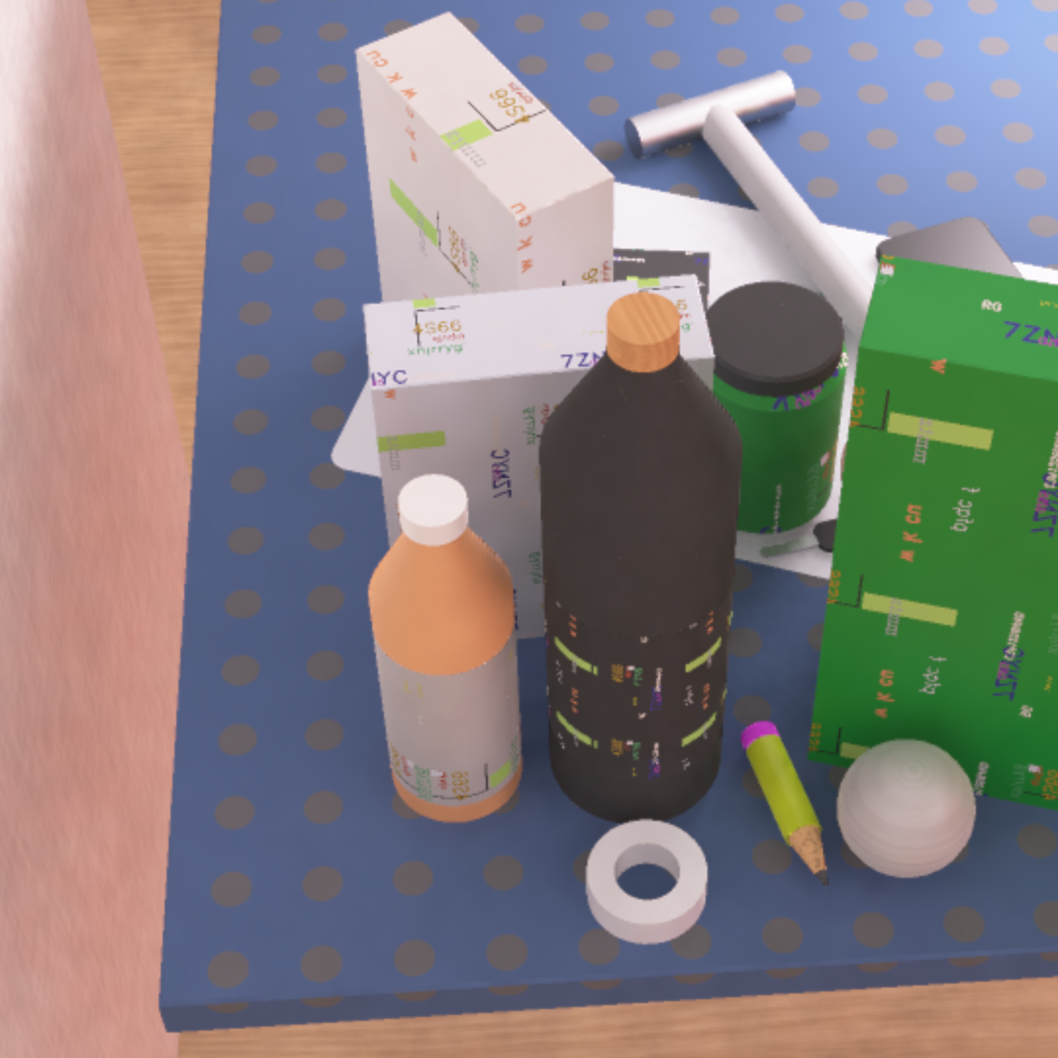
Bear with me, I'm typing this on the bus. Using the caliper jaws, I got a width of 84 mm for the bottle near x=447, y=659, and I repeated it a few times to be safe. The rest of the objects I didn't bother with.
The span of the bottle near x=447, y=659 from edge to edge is 84 mm.
